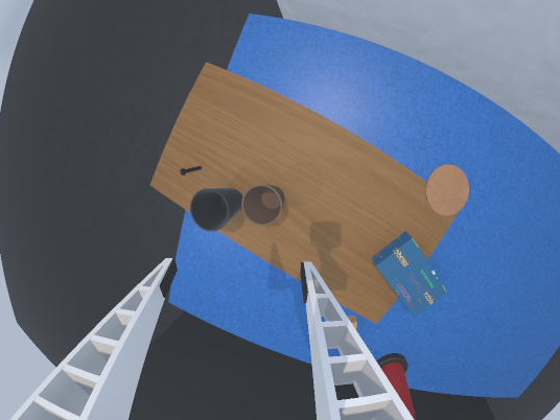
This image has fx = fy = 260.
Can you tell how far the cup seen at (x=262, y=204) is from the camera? around 51.3 cm
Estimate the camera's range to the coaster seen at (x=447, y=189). around 44.1 cm
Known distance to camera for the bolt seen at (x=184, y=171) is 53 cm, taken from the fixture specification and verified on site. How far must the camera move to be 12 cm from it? 41 cm
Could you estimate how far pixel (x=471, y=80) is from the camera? around 55.3 cm
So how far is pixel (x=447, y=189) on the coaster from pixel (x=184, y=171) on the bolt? around 55.4 cm
